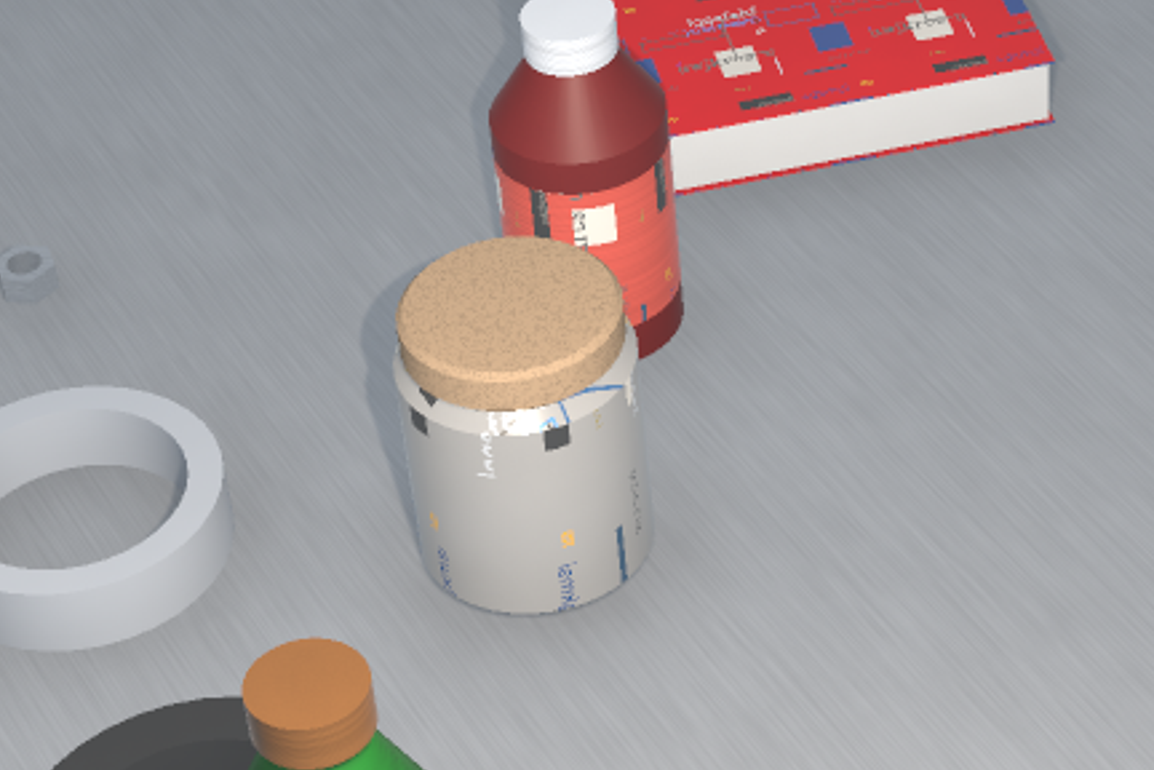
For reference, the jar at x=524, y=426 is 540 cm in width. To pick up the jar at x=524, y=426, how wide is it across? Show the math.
540 cm can't be right, so I'll go by the picture.
Distance ≈ 109.5 cm
Edge pixels: (403, 442), (641, 408)
Span in pixels = √((641 − 403)² + (442 − 408)²) = 240 px
Focal length ≈ 3690 px
Actual span = distance × span in pixels ÷ focal length = 109.5 × 240 ÷ 3690 = 7.1 cm
